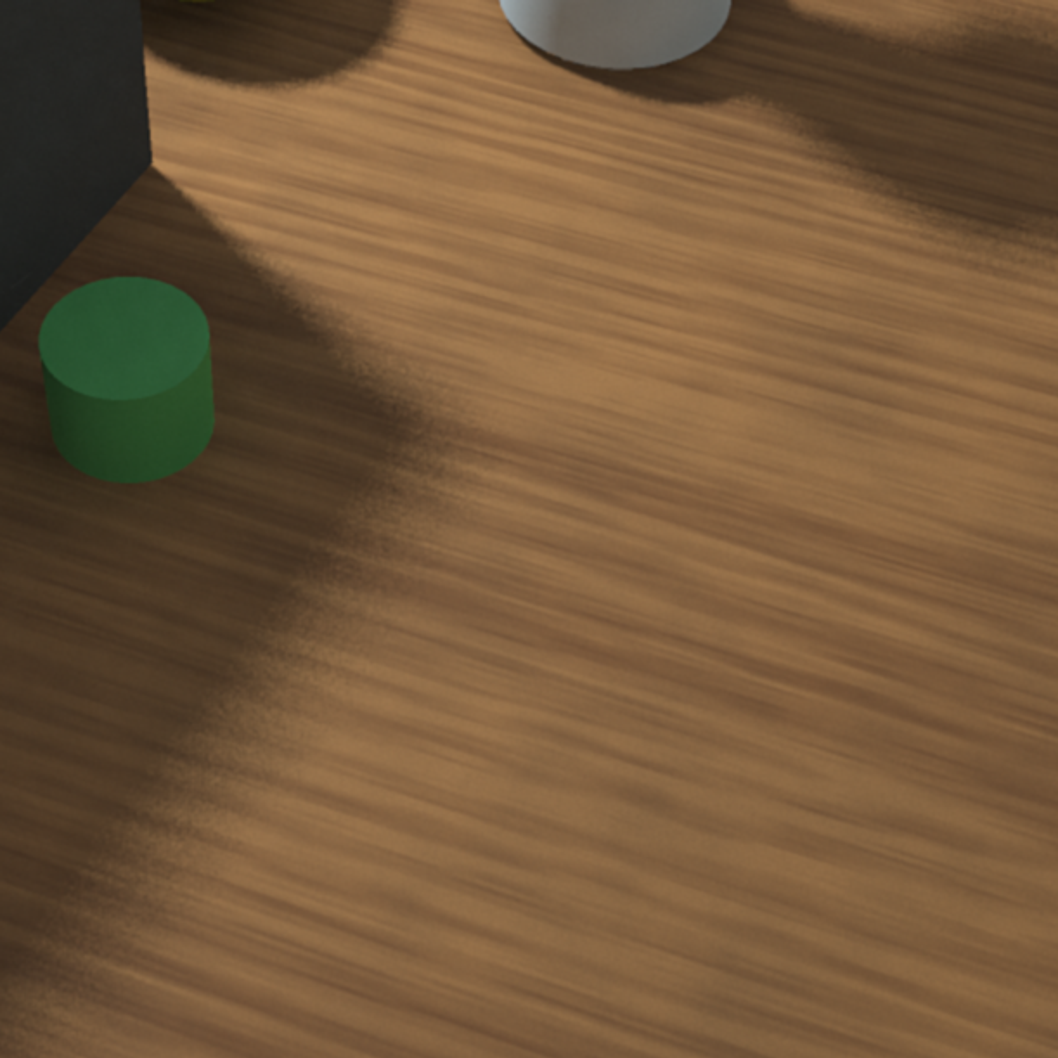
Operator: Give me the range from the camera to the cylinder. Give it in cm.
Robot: 58.9
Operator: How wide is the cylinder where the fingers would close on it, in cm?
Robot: 4.3
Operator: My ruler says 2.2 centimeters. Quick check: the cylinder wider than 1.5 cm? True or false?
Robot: True.
